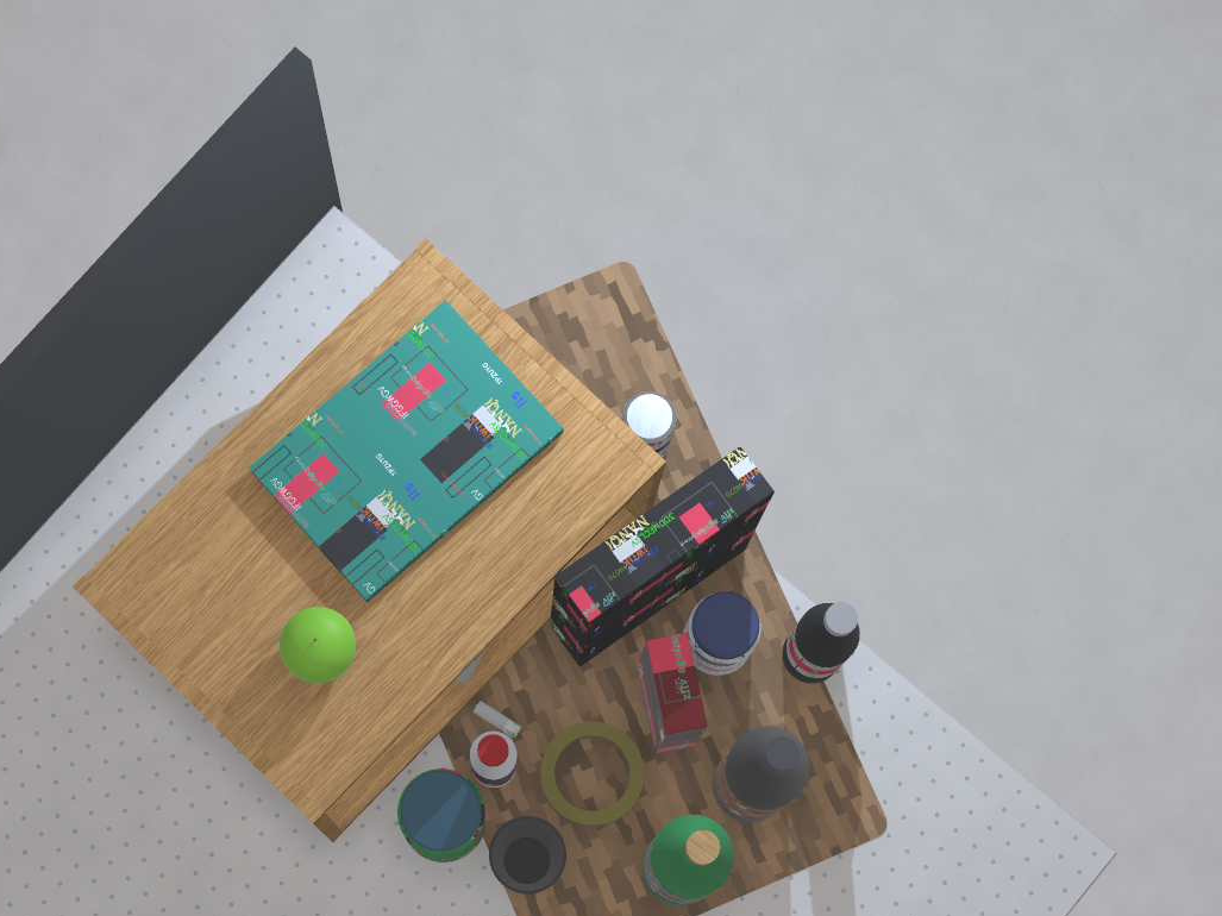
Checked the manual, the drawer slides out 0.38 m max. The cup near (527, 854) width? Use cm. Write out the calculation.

Distance ≈ 237.8 cm
Endpoints: (489, 855), (565, 855)
Apparent size = 565 - 489 = 76 px
Focal length ≈ 2420 px
Real size = distance × apparent size / focal length = 237.8 × 76 / 2420 = 7.5 cm
